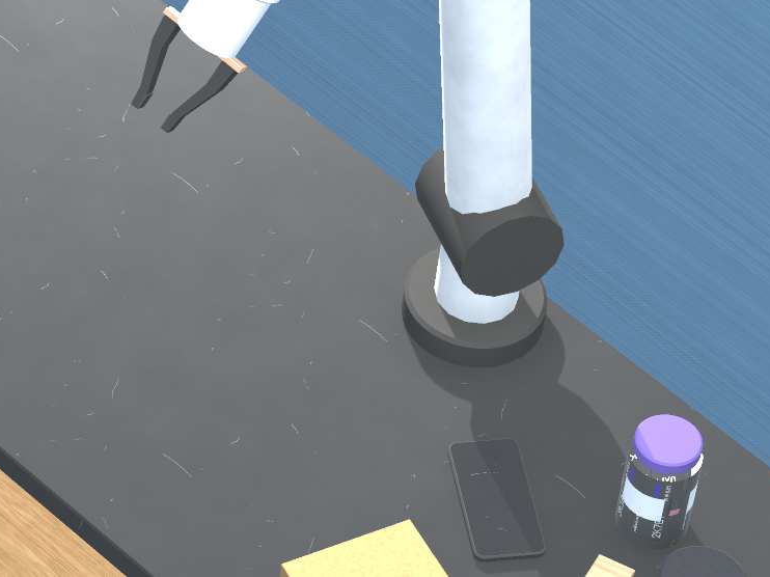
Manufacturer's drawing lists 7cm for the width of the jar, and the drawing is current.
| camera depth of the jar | 432cm. |
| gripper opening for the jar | 7cm. |
